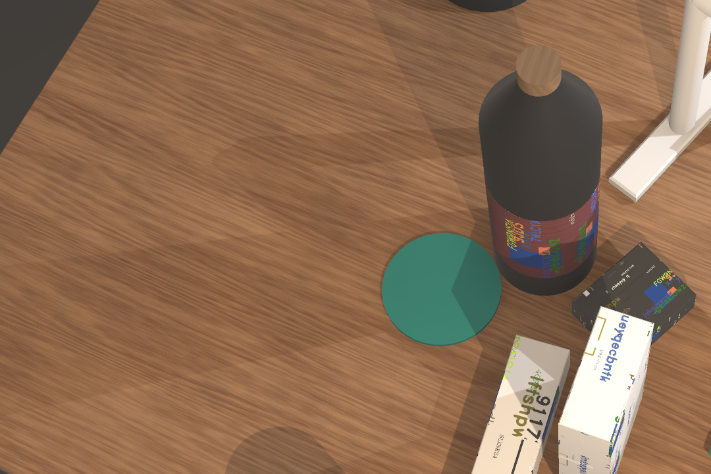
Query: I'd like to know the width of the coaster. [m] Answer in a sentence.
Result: My estimate is 0.1 m.
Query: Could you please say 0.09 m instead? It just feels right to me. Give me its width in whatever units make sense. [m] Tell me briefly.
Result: Looks like 0.1 m.
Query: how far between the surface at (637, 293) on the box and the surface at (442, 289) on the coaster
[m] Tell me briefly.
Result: Close to 0.16 m.
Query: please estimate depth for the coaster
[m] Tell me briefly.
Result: Somewhere near 1.26 m.
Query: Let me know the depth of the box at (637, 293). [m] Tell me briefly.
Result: 1.21 m from the camera.
